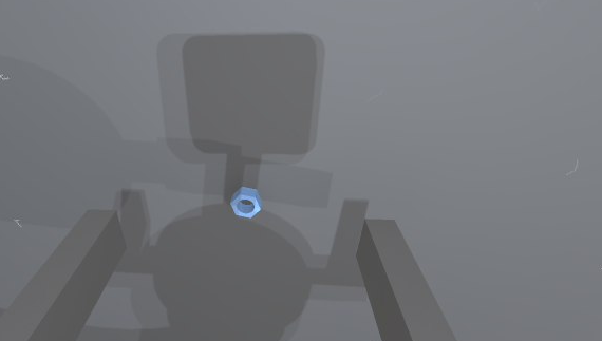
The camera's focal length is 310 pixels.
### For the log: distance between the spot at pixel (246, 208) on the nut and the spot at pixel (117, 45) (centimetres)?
9cm

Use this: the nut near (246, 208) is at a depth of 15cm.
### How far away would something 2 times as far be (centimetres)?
30cm

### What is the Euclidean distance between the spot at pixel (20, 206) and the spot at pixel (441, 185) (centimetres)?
21cm

